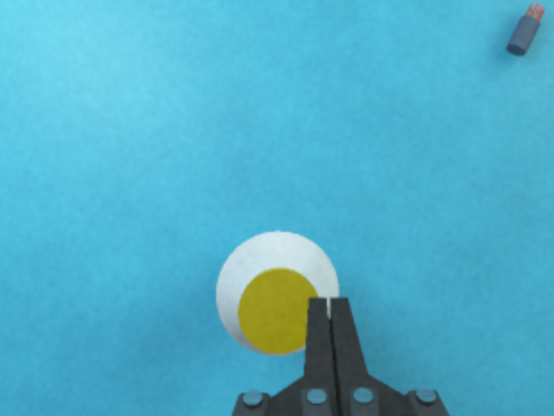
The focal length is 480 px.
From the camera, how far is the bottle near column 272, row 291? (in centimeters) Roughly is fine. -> about 18 centimetres
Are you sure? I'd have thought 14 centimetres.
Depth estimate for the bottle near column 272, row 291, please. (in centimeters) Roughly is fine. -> about 18 centimetres
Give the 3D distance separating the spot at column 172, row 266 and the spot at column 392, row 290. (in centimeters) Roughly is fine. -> about 17 centimetres
